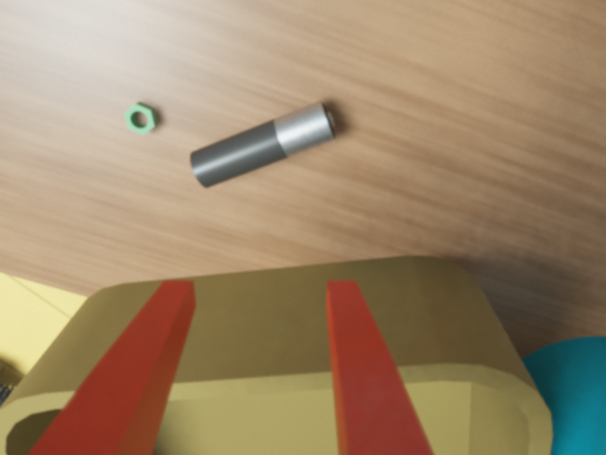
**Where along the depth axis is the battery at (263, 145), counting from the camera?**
about 15.3 centimeters

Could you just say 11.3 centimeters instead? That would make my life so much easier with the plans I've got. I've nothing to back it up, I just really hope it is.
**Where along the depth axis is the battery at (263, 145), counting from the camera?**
about 15.3 centimeters

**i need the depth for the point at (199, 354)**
about 14.8 centimeters

